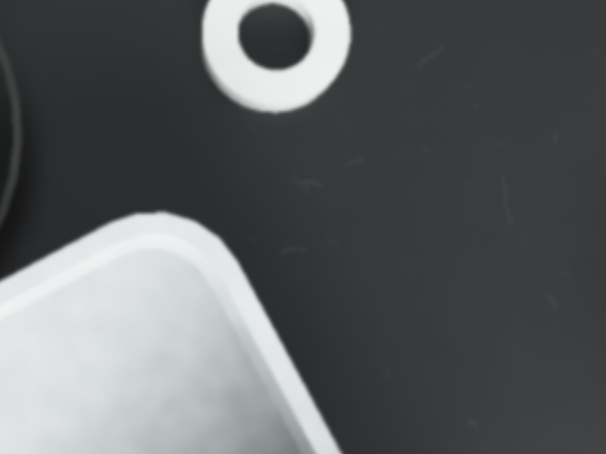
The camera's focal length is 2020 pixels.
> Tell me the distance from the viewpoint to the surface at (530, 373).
Approximately 84.2 centimetres.
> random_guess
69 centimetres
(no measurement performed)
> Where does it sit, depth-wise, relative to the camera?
About 84.2 centimetres.
